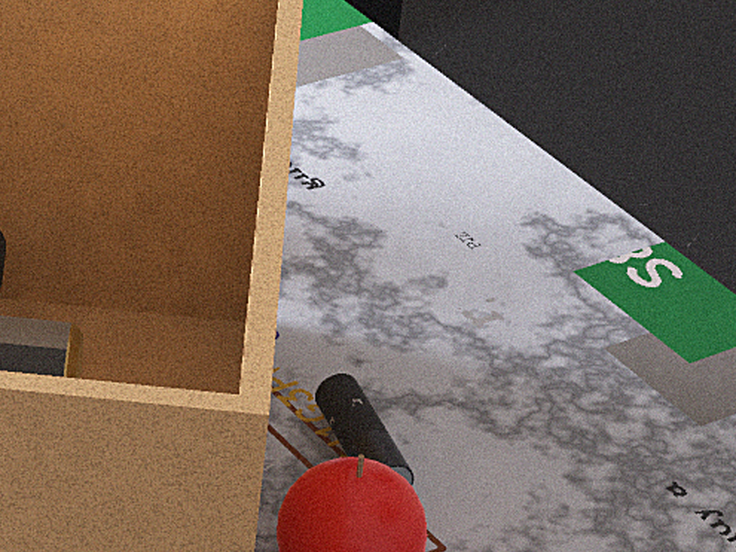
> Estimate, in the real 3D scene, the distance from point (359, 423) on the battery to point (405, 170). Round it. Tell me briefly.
The distance from point (359, 423) on the battery to point (405, 170) is 25 cm.
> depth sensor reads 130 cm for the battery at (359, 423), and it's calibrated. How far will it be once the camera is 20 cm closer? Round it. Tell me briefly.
That would be 110 cm.
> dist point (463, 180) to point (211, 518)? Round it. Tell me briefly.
Straight-line distance, point (463, 180) to point (211, 518): 56 cm.
